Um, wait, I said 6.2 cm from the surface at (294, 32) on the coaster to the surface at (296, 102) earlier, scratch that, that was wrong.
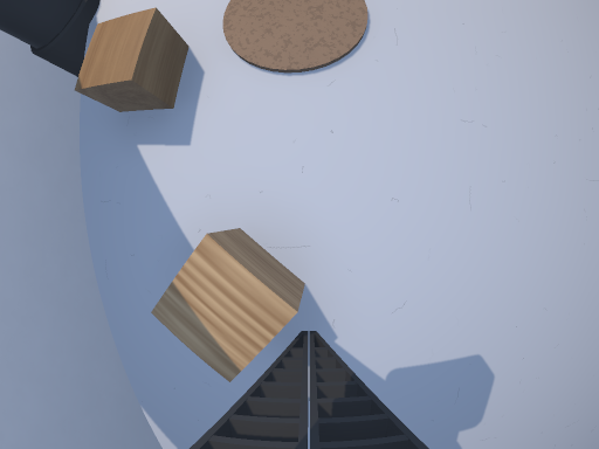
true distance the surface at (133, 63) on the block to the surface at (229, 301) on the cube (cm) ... 12.7
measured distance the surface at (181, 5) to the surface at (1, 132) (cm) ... 44.7
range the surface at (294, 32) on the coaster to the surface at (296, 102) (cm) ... 4.9
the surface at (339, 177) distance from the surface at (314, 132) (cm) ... 2.9
